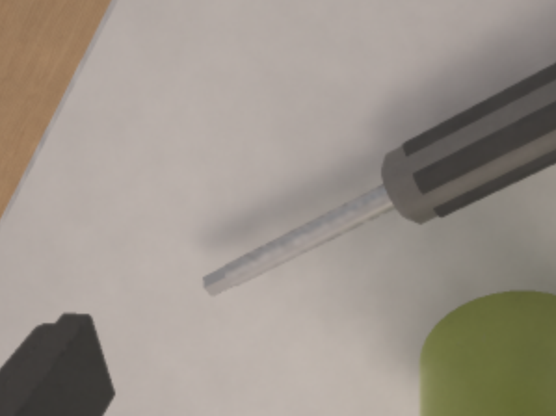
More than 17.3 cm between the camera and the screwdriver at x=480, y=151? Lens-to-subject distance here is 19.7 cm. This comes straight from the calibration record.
yes

